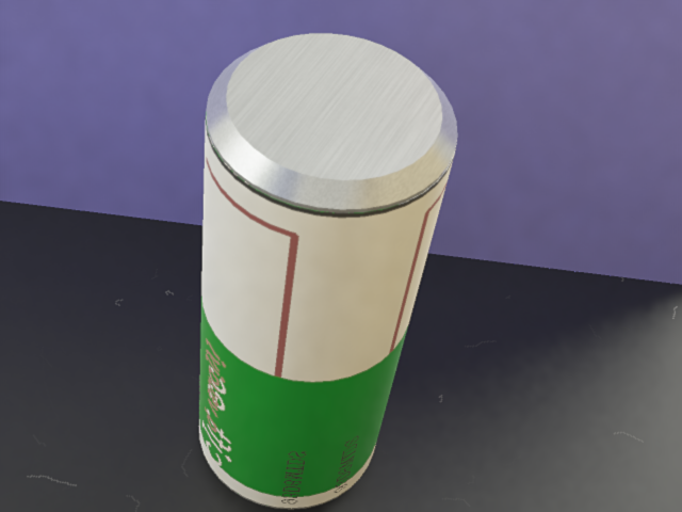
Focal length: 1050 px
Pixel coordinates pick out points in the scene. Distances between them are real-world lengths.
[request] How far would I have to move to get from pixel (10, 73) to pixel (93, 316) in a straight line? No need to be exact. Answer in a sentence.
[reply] The straight-line distance between pixel (10, 73) and pixel (93, 316) is 3 inches.
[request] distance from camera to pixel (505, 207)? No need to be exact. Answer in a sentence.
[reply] The camera sees pixel (505, 207) at a depth of 14 inches.
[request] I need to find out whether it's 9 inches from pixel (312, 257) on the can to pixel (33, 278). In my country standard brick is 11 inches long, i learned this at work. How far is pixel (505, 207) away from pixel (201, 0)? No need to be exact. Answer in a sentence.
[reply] The 3D distance between pixel (505, 207) and pixel (201, 0) comes to 5 inches.
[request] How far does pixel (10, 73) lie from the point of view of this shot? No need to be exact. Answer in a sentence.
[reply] The camera sees pixel (10, 73) at a depth of 13 inches.
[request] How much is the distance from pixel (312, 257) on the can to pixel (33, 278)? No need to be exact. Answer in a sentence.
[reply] Between pixel (312, 257) on the can and pixel (33, 278), the distance is 6 inches.
